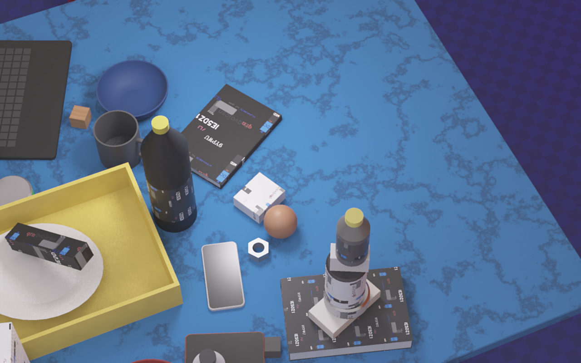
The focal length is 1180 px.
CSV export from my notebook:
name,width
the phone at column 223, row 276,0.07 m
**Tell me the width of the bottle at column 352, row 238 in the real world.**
0.06 m

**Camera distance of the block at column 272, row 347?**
2.24 m.

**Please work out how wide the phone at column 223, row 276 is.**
0.07 m wide.

